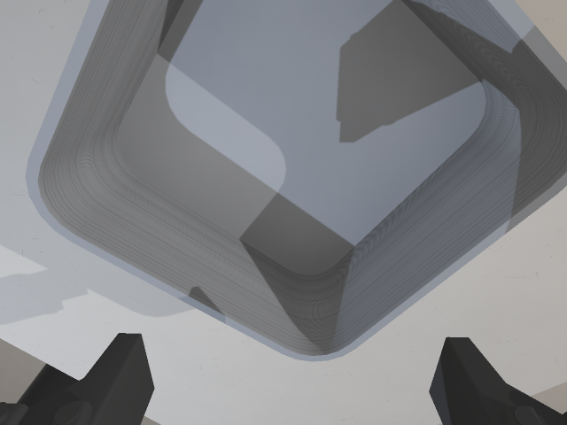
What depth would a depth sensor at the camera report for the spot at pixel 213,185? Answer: About 191 millimeters
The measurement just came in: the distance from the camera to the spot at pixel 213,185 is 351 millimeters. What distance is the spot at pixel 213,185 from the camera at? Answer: 351 millimeters
